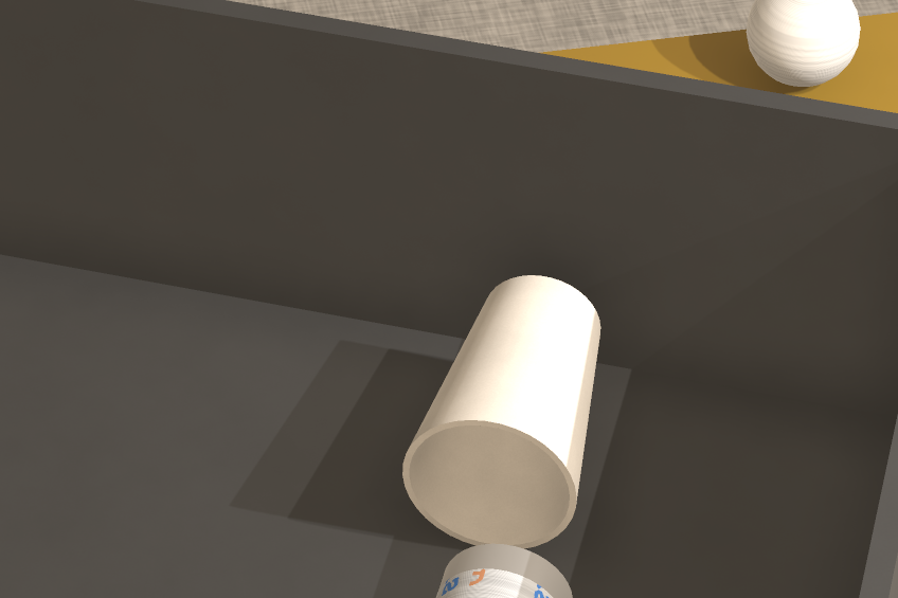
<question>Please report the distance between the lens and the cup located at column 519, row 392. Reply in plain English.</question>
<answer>1.61 meters or so.</answer>
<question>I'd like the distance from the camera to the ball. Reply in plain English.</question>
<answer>Around 1.86 meters.</answer>
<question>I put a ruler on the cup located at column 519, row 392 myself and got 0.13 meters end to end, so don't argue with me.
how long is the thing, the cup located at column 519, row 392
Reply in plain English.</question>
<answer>0.13 meters, as you mentioned.</answer>
